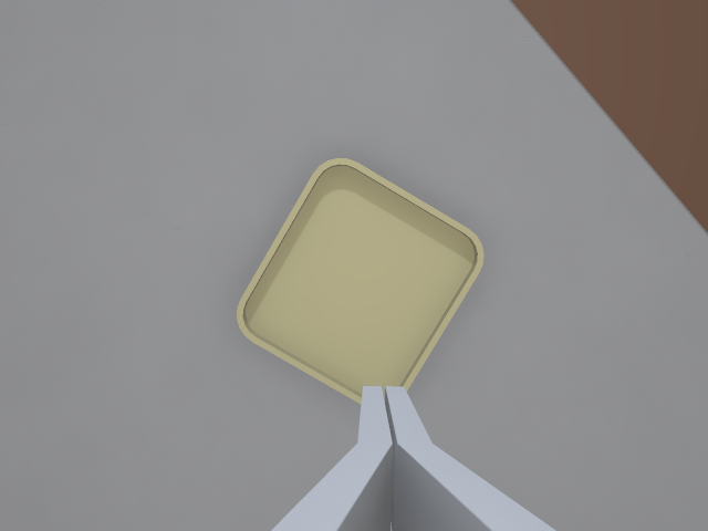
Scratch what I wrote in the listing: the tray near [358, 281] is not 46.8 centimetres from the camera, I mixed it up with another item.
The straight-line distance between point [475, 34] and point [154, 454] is 29.6 centimetres.
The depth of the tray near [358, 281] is 31.2 centimetres.
